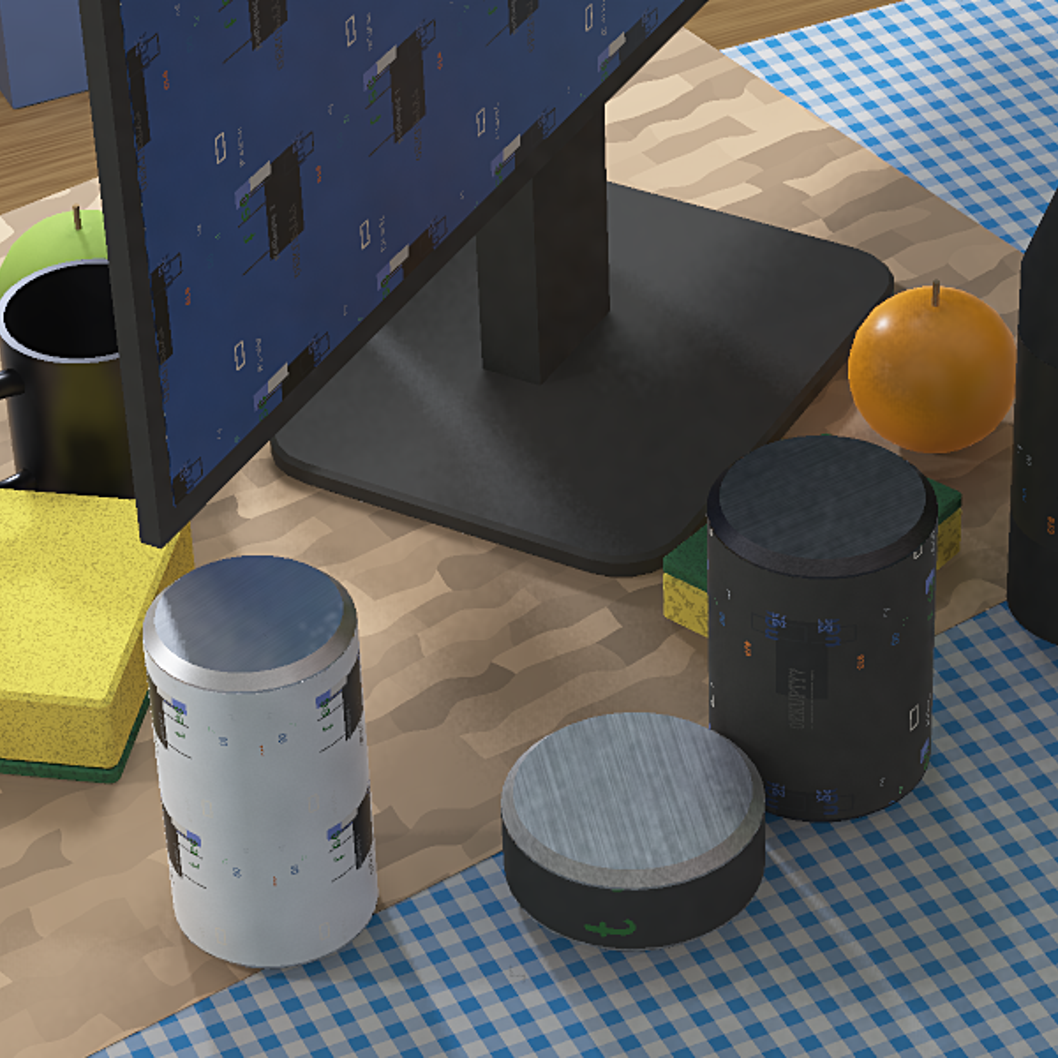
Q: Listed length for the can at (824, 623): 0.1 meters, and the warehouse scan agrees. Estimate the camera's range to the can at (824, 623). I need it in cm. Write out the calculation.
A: Physical size = 10.0 cm, as given
Endpoints: (822, 436), (822, 820)
Apparent size = 820 - 436 = 384 px
Focal length ≈ 4210 px
Depth = focal length * physical size / apparent size = 4210 * 10.0 / 384 = 109.6 cm
